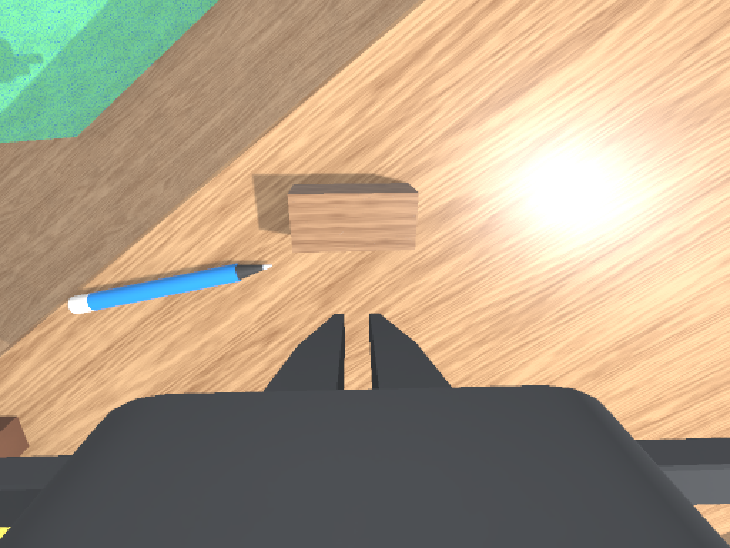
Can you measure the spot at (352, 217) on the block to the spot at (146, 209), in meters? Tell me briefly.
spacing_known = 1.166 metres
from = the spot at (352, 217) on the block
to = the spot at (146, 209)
It's 1.166 metres.
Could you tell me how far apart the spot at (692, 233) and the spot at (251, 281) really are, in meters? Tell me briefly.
I get 0.335 metres.
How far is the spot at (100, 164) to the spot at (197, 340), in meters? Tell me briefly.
Straight line: 1.107 metres.
